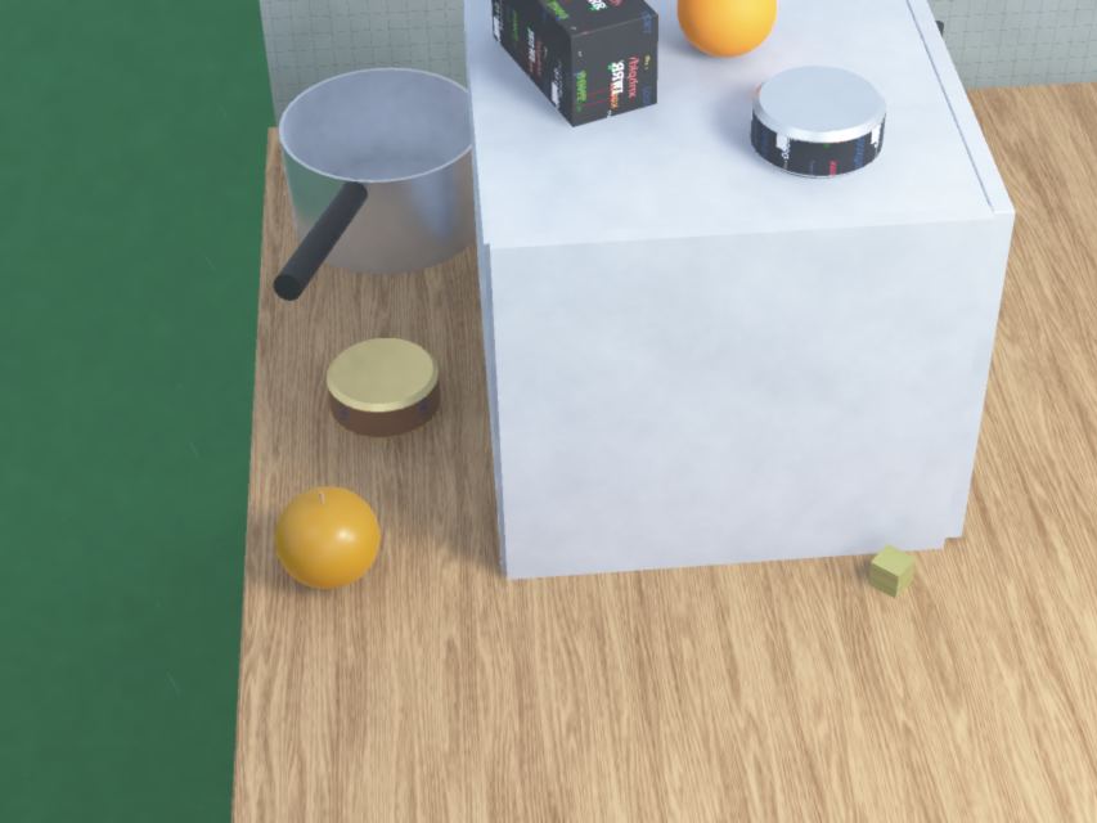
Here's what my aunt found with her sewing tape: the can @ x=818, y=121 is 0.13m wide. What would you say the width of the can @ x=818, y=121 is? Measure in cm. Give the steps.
Actual size = 13.0 cm (from the question)
There's nothing to calculate: the width is 13.0 cm.
